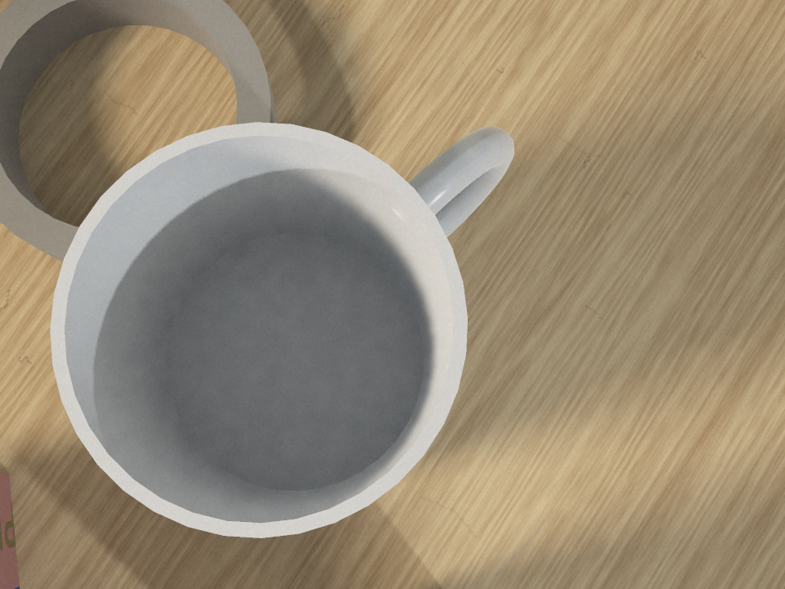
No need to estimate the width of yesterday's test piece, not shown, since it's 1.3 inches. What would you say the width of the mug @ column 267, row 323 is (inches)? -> 3.4
